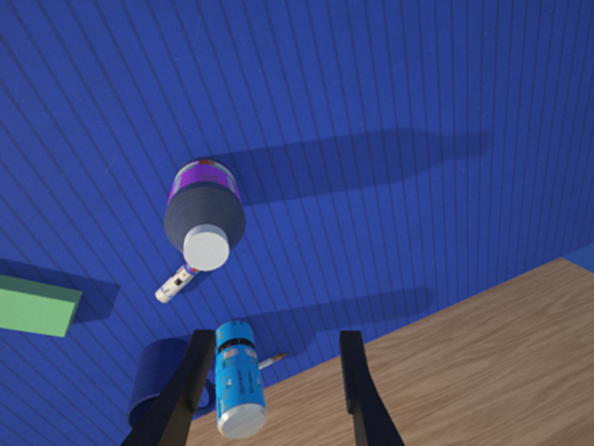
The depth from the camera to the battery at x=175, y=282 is 363 millimetres.
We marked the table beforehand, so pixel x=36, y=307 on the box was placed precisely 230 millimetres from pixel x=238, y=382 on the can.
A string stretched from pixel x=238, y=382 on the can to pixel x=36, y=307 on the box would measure 230 millimetres.
